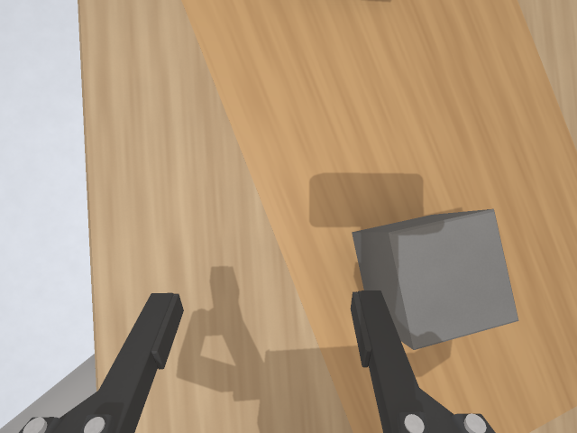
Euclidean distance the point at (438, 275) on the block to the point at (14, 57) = 131.5cm
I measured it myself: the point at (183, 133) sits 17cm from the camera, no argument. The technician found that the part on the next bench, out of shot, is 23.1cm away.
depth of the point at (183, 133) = 17cm
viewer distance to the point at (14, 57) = 92.4cm
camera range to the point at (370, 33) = 18.6cm
